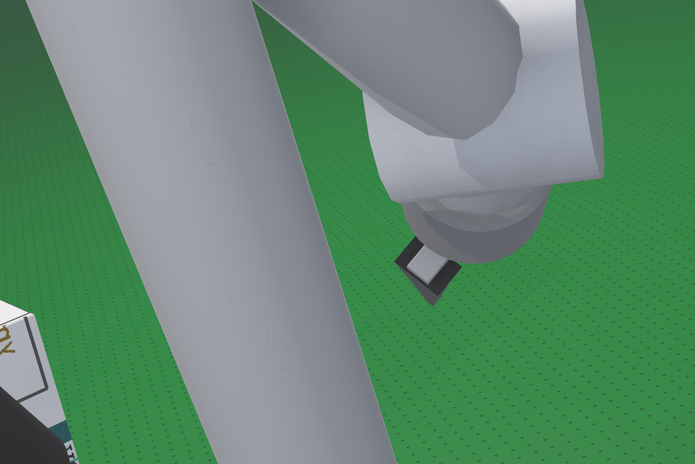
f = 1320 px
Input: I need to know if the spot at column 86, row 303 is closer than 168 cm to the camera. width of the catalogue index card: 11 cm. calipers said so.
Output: Yes.
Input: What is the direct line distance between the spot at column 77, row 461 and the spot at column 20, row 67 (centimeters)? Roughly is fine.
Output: About 231 cm.
